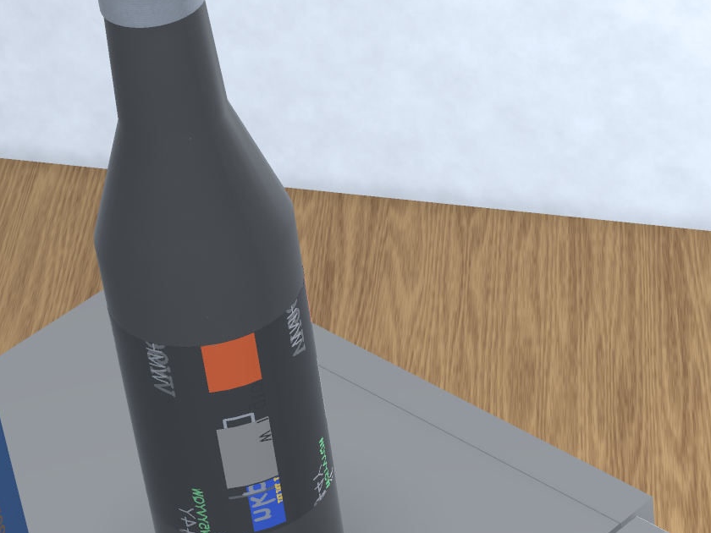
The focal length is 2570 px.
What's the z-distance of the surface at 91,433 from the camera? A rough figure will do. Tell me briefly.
91 centimetres.
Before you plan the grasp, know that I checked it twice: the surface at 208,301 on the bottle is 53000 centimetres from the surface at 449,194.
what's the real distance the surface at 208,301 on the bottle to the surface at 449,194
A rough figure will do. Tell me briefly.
Roughly 309 centimetres. The 53000 centimetres figure must have the wrong number or unit.
